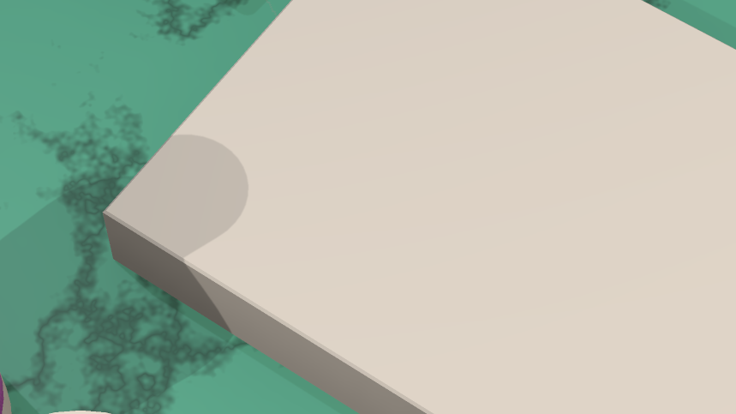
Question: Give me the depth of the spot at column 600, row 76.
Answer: Roughly 53.5 cm from the viewpoint.

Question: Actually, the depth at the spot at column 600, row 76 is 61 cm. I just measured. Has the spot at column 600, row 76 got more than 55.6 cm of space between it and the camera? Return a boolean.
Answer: true

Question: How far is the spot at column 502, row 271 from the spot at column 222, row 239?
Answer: Straight line: 9.5 cm.

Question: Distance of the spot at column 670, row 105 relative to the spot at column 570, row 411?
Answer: 12.6 cm

